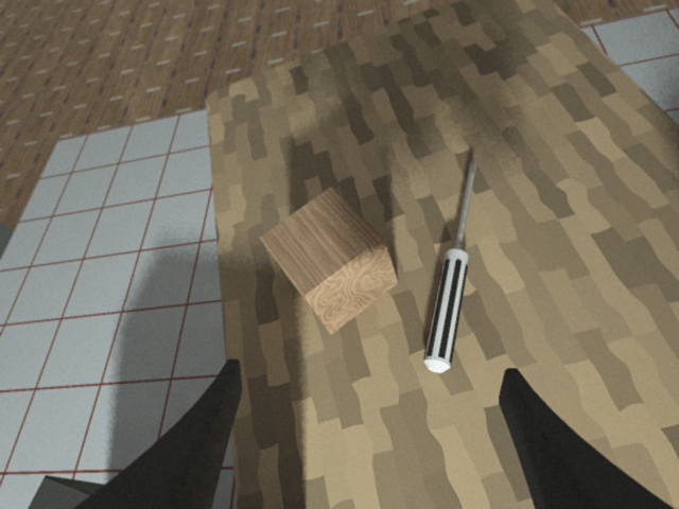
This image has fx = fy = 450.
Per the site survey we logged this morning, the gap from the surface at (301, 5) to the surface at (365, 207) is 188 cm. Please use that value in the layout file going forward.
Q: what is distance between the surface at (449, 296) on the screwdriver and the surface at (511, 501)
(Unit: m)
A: 0.117 m.
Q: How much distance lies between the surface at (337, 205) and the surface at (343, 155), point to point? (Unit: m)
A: 0.121 m.
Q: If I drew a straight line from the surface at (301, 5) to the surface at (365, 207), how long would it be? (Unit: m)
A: 1.88 m.
